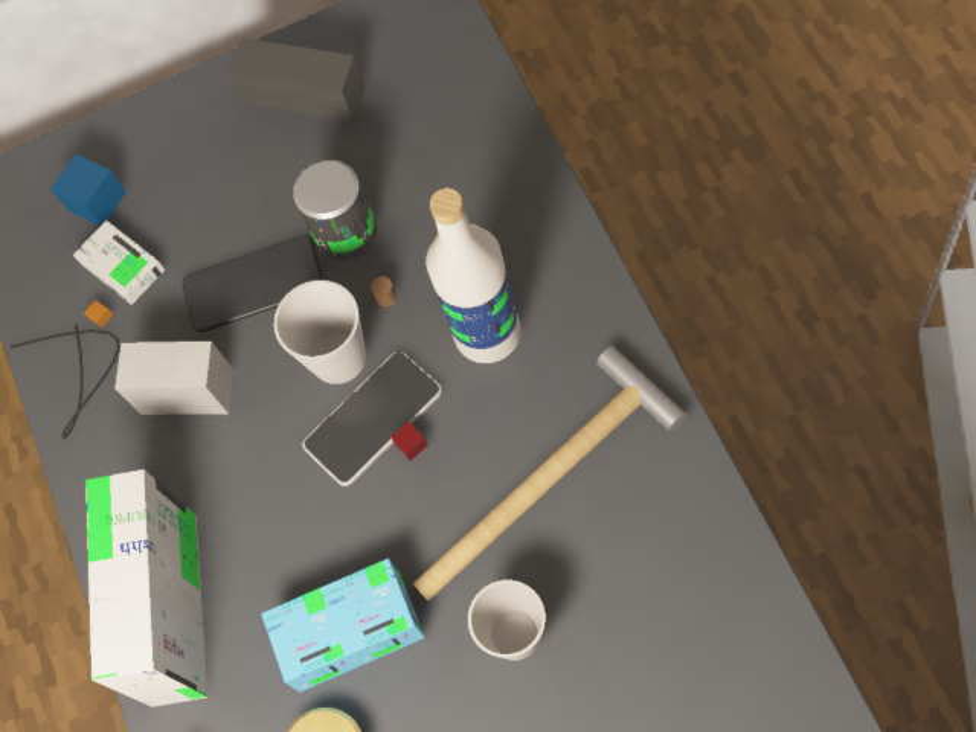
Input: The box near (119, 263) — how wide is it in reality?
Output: 0.06m
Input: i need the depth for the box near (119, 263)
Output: 1.65m
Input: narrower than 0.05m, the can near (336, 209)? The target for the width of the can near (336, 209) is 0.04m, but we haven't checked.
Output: No
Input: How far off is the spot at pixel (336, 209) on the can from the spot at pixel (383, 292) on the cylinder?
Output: 0.11m
